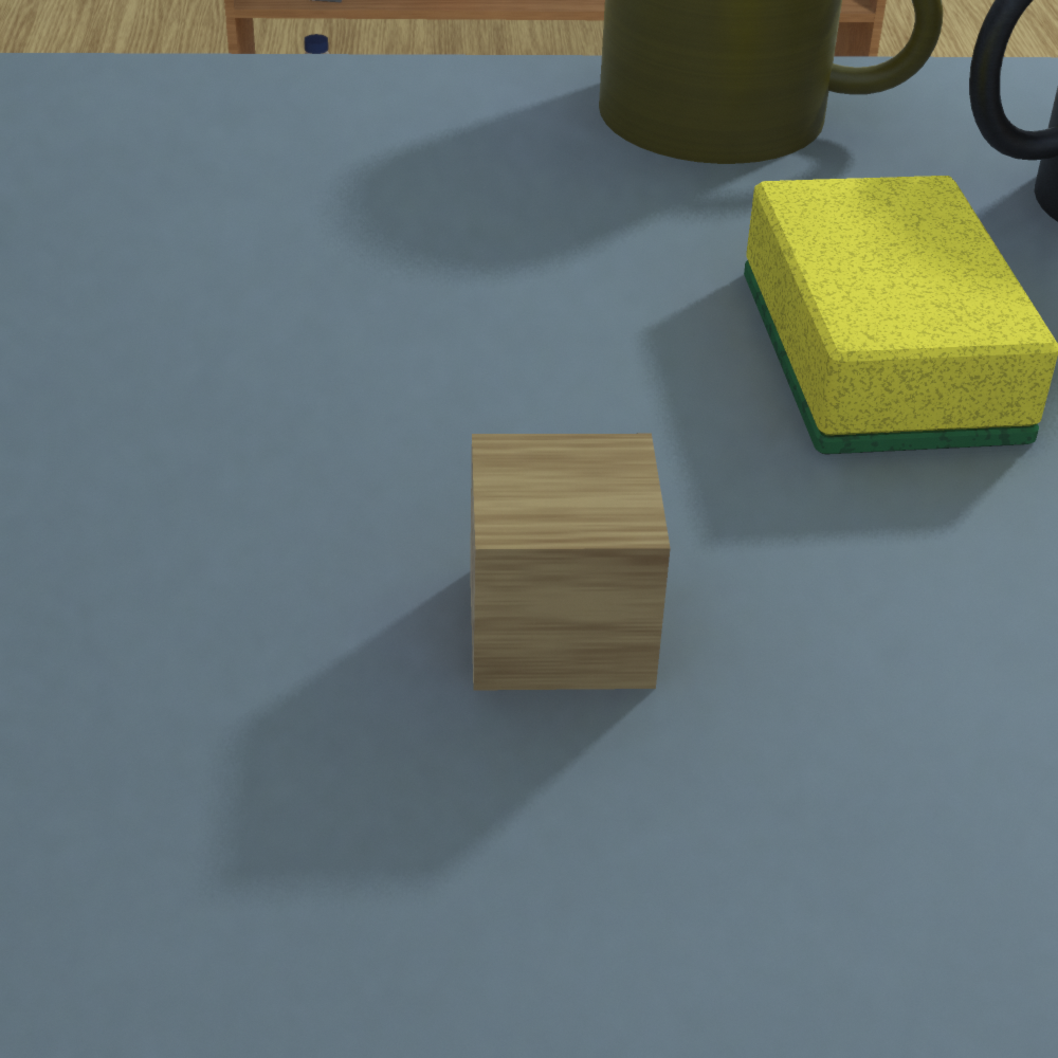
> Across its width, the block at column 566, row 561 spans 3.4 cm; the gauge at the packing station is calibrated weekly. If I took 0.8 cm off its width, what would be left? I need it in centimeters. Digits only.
2.6
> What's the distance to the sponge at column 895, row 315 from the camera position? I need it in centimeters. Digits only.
38
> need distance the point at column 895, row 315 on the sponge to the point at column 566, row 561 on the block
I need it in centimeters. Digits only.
11.4
